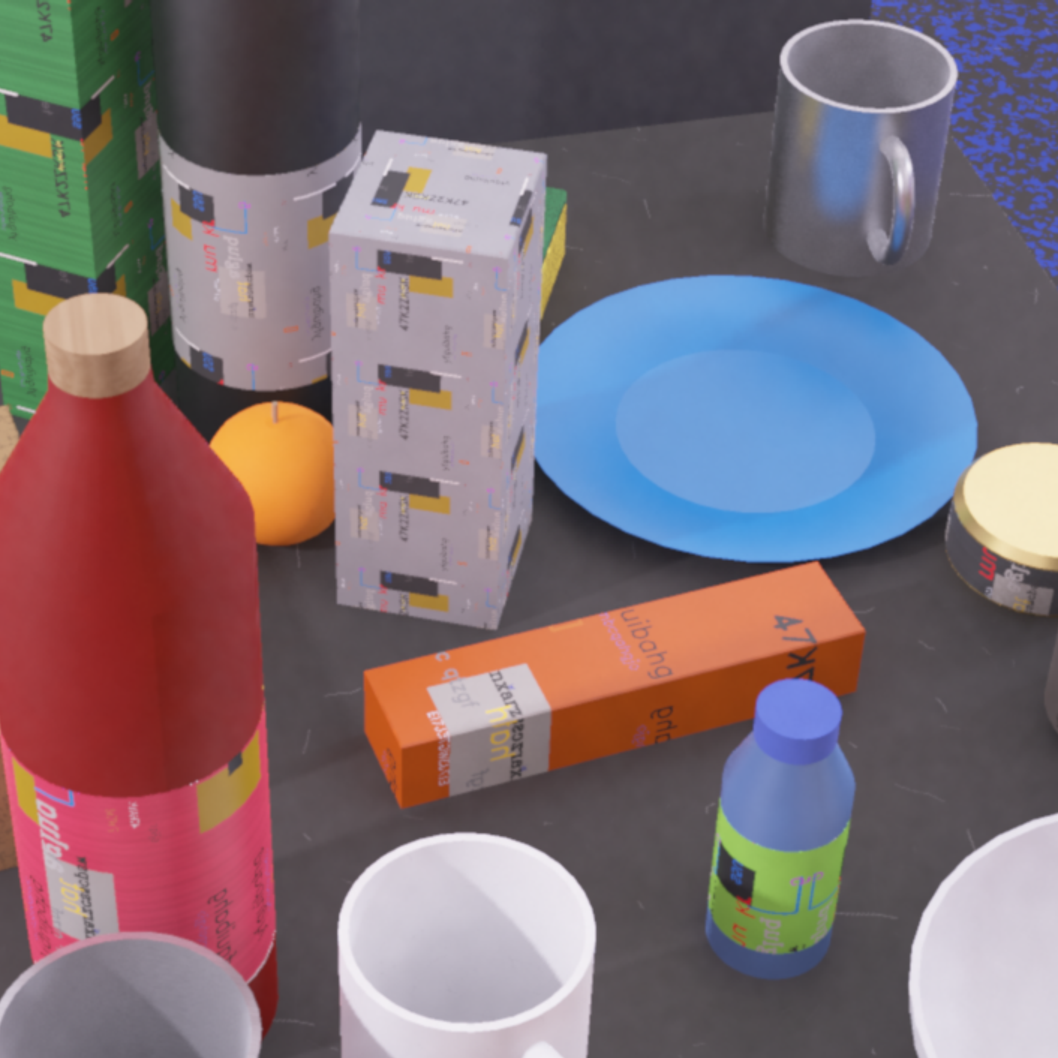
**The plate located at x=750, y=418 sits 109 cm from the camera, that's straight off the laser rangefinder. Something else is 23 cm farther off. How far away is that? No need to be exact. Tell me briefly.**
Going by the figure you gave, it's 132 cm.

